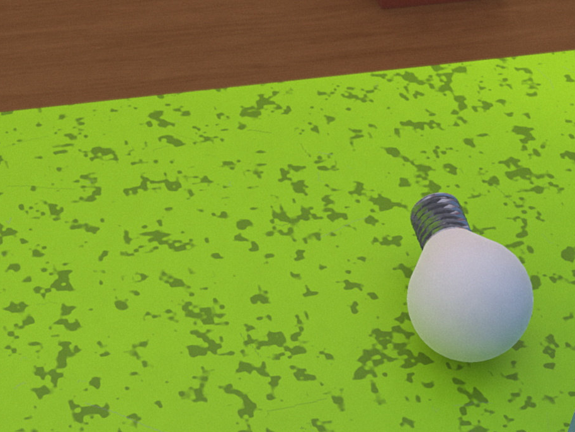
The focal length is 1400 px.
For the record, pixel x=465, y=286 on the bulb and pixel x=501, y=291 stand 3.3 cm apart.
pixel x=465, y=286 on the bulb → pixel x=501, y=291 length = 3.3 cm.
